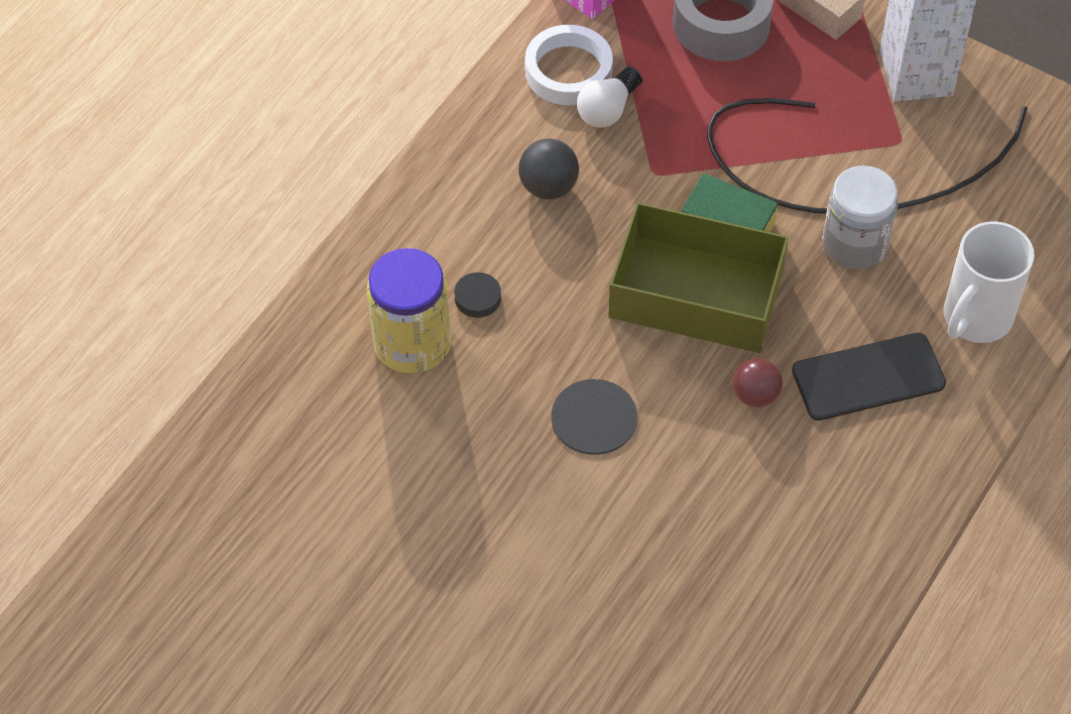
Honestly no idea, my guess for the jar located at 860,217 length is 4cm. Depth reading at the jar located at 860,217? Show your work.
Physical span ~ 11.2 cm
Edges: (850, 267), (870, 166)
Apparent span = sqrt((870 - 850)**2 + (267 - 166)**2) = 103 px
Focal length ~ 2190 px
Depth = focal length * physical span / apparent span = 2190 * 11.2 / 103 = 238.1 cm
